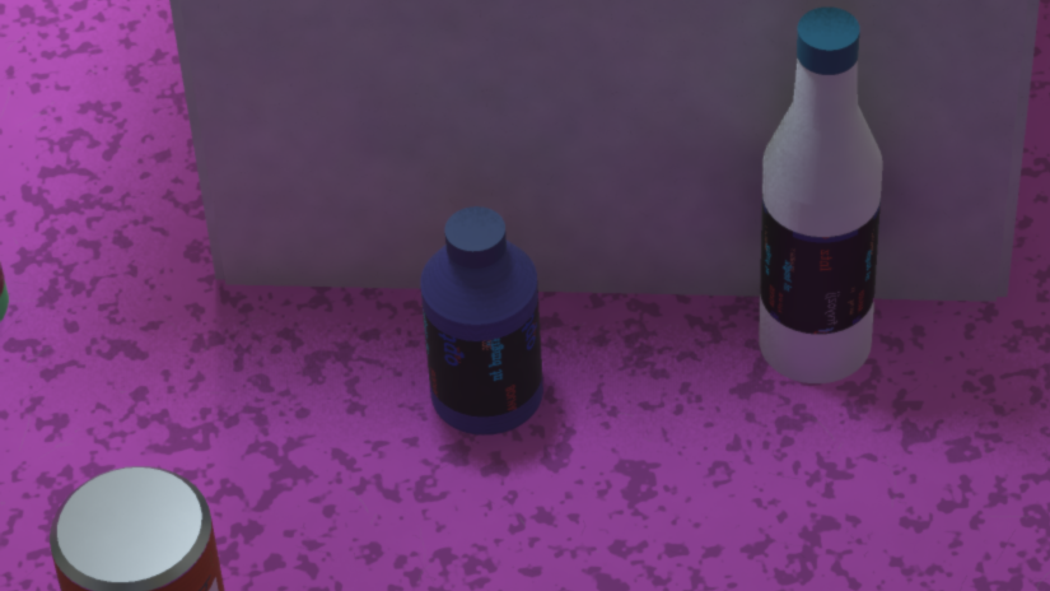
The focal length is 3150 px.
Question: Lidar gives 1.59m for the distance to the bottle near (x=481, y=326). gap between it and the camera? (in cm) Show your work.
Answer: Depth = 159.0 cm (your figure)
There's nothing to calculate: the depth is 159.0 cm.
